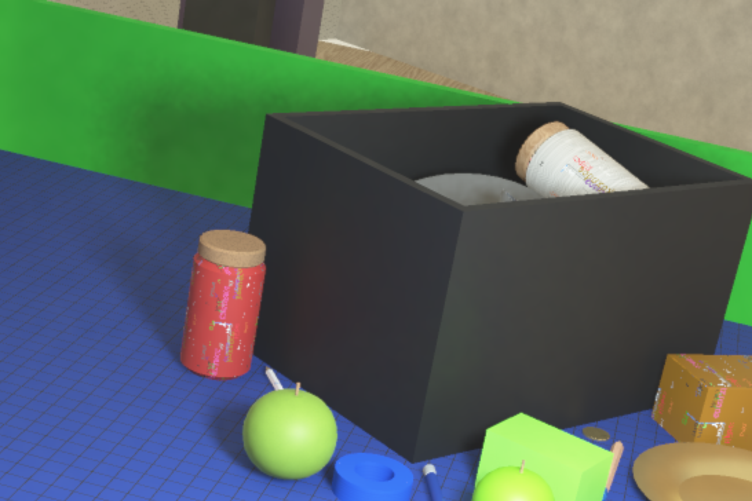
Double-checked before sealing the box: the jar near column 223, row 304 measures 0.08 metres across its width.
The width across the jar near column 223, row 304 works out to 0.08 metres.
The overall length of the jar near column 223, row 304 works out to 0.17 metres.
